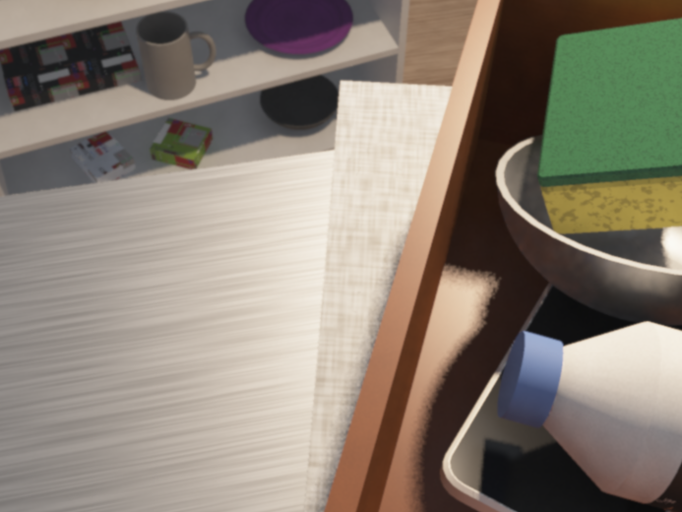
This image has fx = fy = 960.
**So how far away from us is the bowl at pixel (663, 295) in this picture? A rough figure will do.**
34 cm

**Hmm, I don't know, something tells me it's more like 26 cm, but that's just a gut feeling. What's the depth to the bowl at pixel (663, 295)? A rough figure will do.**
34 cm

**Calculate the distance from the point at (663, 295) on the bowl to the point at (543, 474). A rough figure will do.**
8 cm

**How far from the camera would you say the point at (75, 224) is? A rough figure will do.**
49 cm

